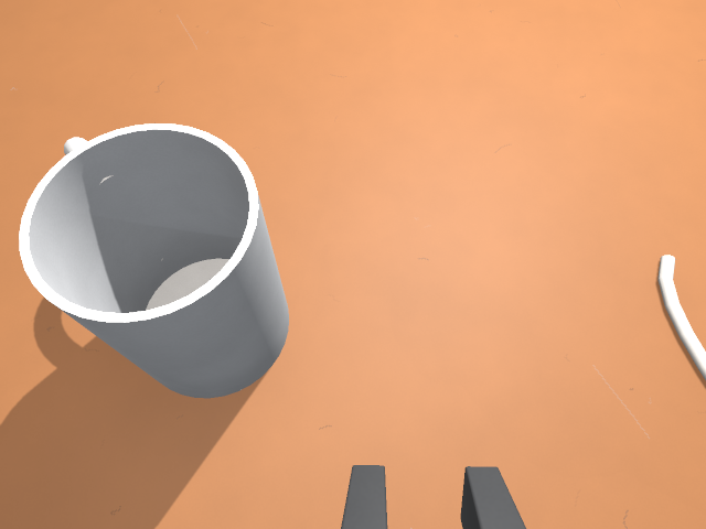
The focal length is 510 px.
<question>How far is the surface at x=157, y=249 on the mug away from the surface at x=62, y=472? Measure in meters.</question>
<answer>0.107</answer>
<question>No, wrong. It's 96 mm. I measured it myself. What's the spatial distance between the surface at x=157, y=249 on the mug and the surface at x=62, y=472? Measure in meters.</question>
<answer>0.096</answer>
